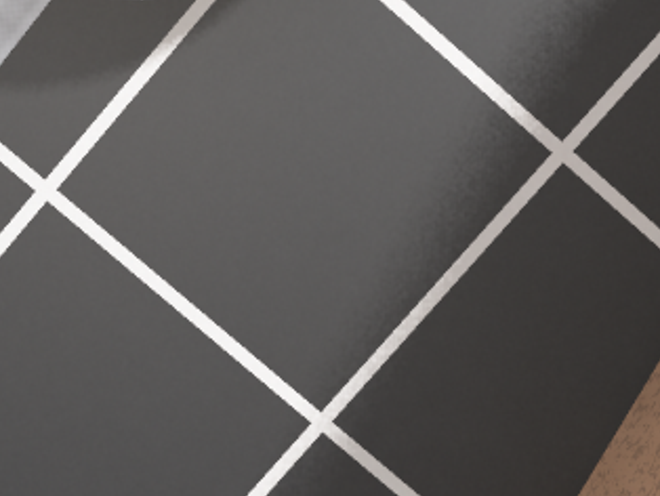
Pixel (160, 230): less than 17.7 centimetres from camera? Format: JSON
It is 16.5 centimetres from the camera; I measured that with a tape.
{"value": true}

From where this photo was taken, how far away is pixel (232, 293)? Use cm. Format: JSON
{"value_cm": 16.7}

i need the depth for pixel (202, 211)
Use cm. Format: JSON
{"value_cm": 16.5}

